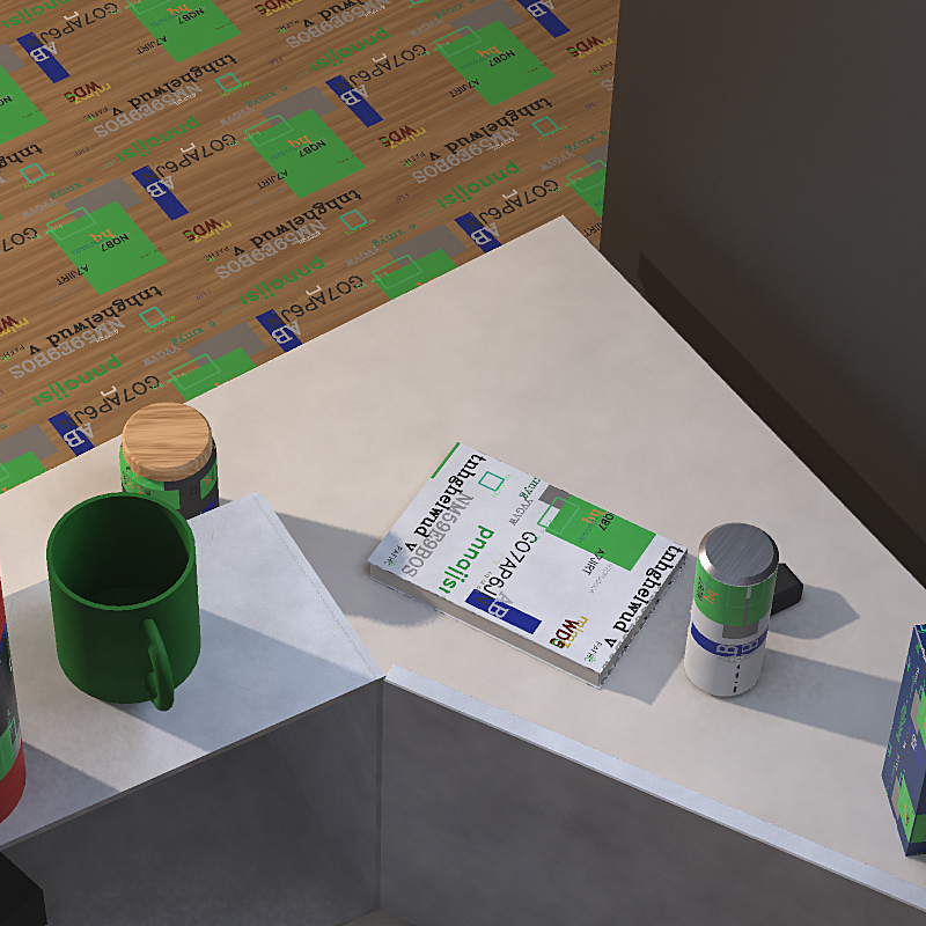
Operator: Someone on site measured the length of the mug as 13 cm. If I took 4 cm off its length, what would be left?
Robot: 9 cm
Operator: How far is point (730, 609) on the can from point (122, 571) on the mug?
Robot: 46 cm
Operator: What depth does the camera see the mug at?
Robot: 213 cm
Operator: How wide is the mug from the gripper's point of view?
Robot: 9 cm
